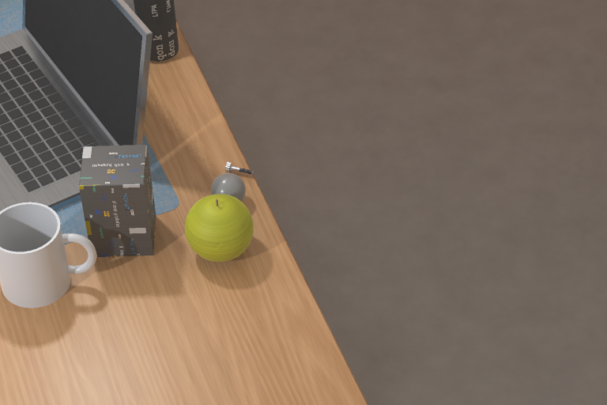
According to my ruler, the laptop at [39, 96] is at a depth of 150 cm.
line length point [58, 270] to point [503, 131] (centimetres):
121
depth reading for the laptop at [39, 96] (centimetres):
150
